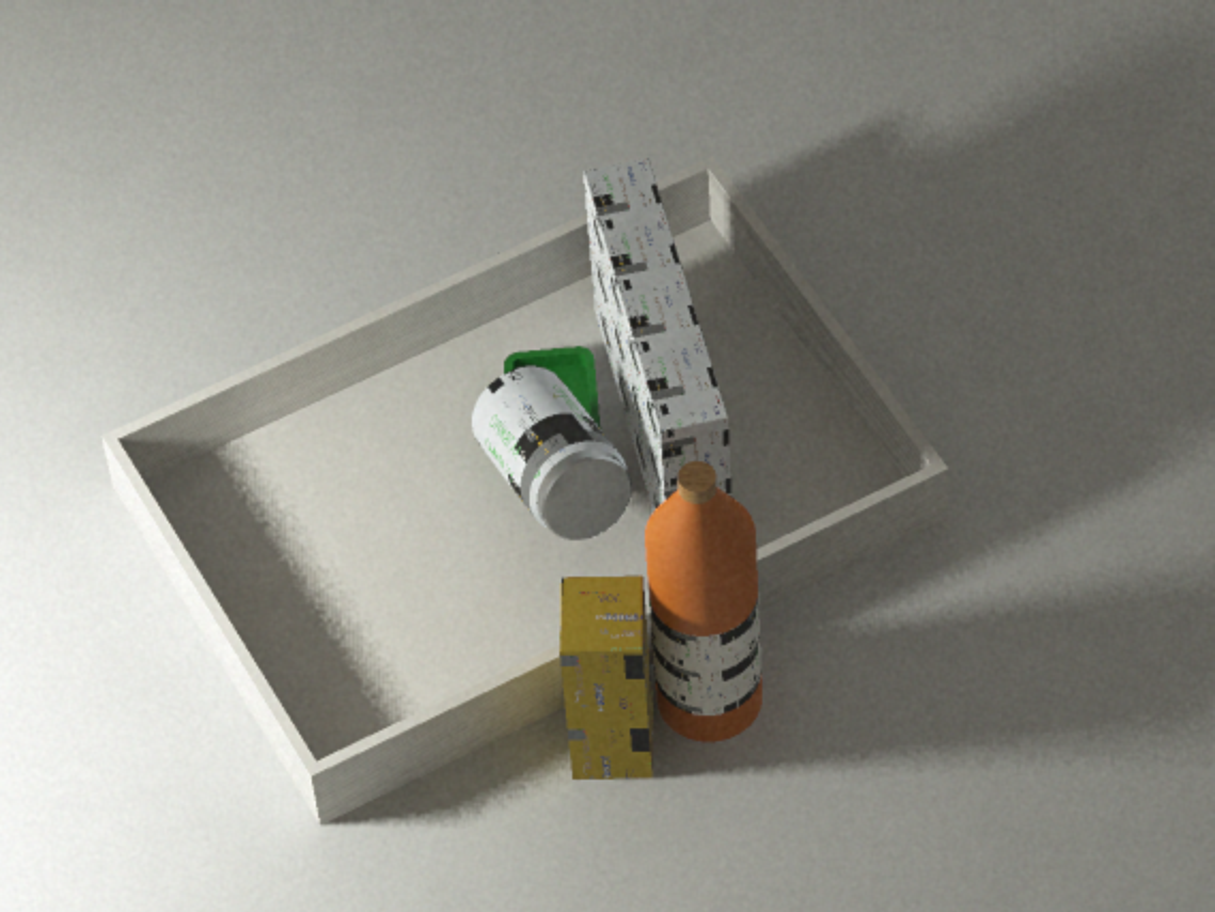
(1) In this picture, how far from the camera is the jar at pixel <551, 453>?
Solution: Measured from the camera, the jar at pixel <551, 453> is 3.81 metres away.
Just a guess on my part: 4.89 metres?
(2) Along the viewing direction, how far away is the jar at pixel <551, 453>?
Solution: In camera coordinates, the jar at pixel <551, 453> has a depth of 3.81 metres.
